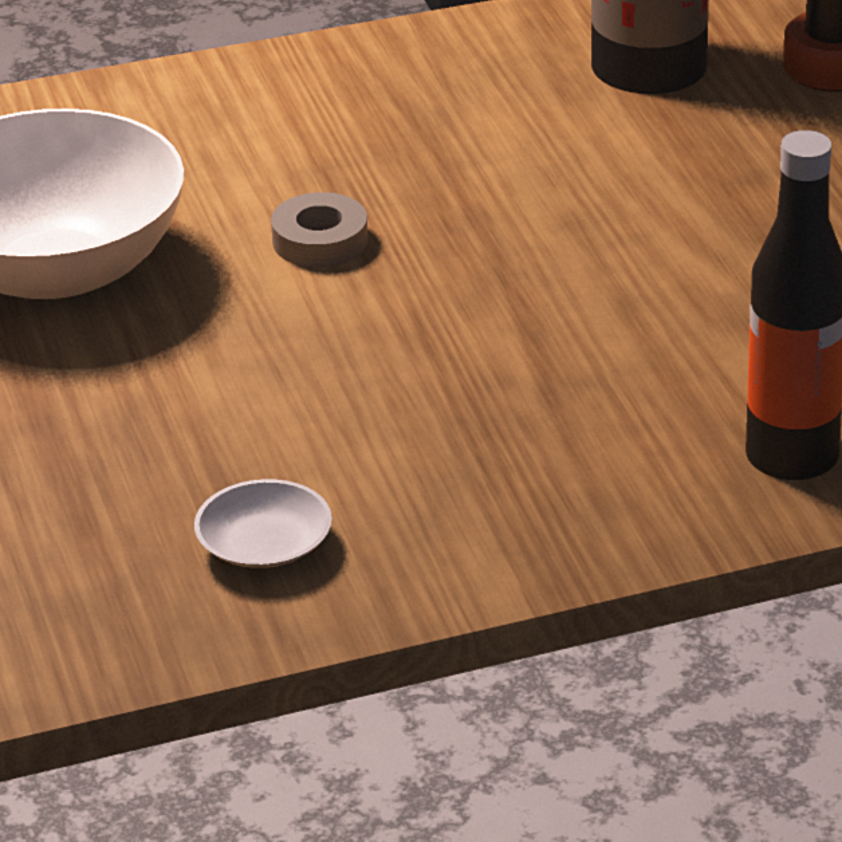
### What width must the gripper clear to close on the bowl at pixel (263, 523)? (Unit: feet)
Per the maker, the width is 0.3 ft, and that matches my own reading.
0.3 ft.

